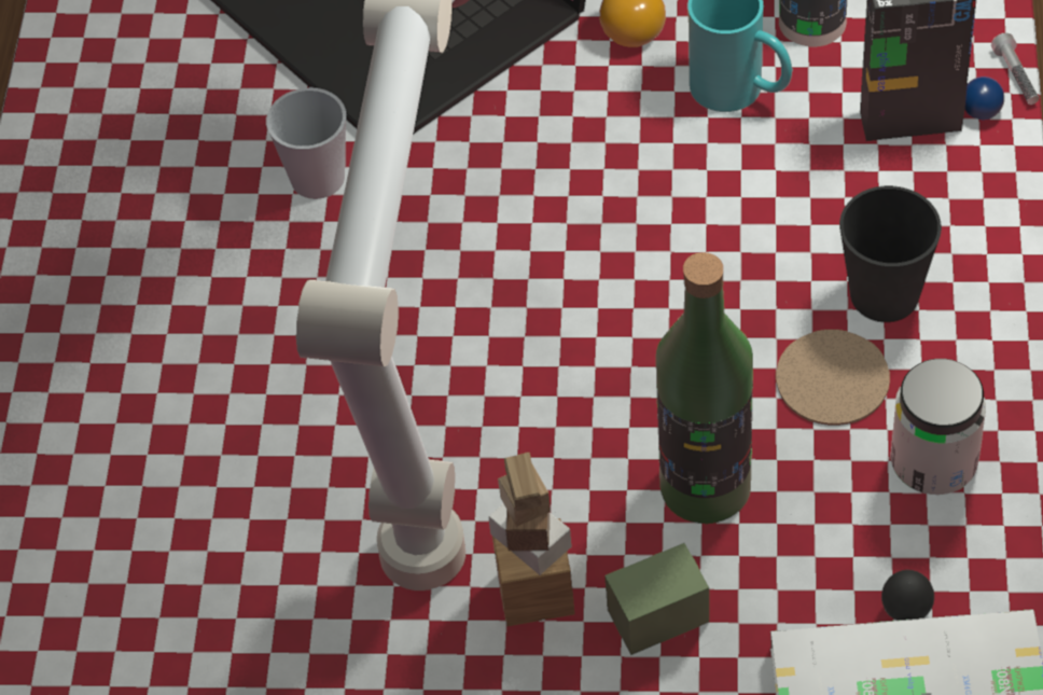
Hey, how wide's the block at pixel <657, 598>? 0.08 m
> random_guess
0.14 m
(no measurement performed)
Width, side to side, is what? 0.08 m
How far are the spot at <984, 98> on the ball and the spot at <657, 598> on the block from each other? 0.61 m
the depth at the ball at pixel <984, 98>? 2.44 m
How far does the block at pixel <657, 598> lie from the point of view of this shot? 2.11 m
